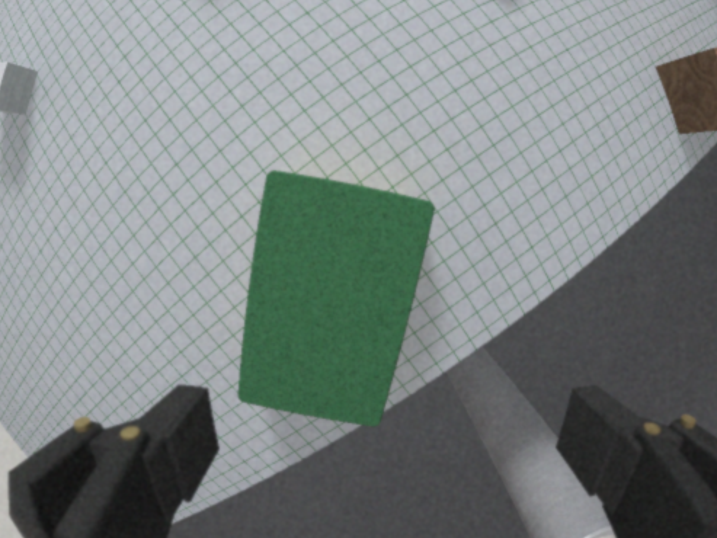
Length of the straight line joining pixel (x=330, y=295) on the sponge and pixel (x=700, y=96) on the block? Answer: 25.9 centimetres
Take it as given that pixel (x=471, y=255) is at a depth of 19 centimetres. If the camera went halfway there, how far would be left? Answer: 9.5 centimetres
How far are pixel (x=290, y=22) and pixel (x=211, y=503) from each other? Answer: 32 centimetres
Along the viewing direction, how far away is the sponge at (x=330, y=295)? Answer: 15.7 centimetres
